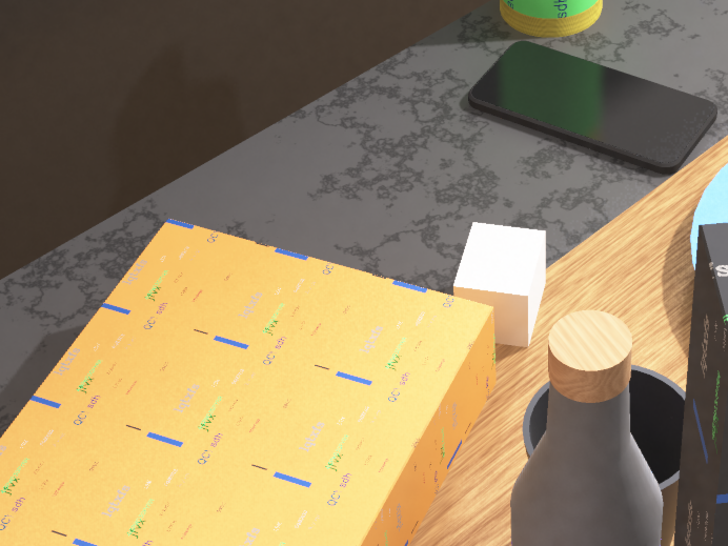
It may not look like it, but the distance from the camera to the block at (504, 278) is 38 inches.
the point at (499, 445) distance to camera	36.8 inches
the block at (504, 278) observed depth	38 inches
